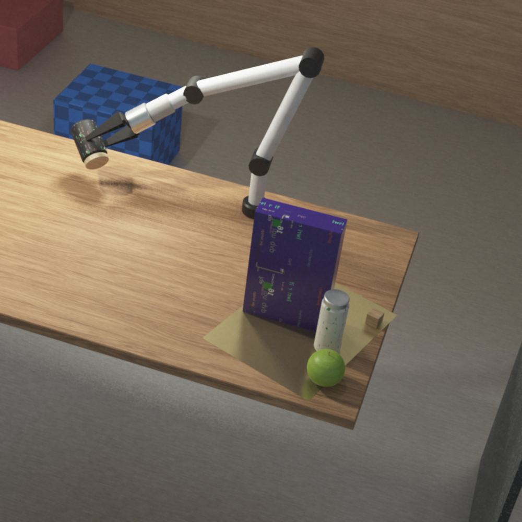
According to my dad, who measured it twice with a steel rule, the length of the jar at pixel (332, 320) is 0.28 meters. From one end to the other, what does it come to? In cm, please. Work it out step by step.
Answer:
Actual span = 28.0 cm (your figure)
So the length is 28.0 cm.
